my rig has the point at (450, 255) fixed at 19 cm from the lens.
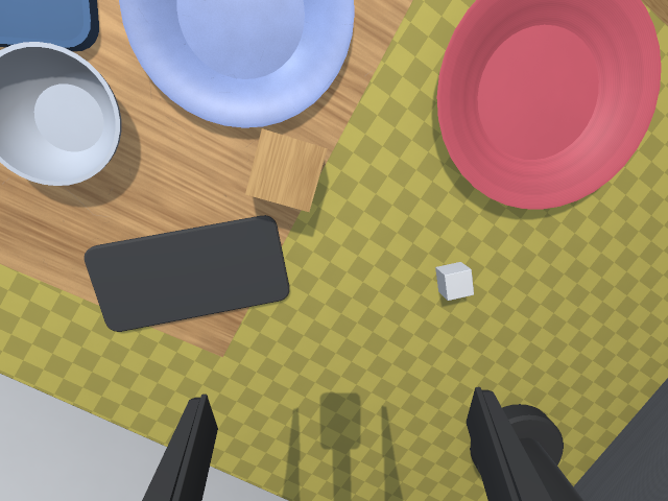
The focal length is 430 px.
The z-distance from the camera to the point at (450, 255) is 19 cm.
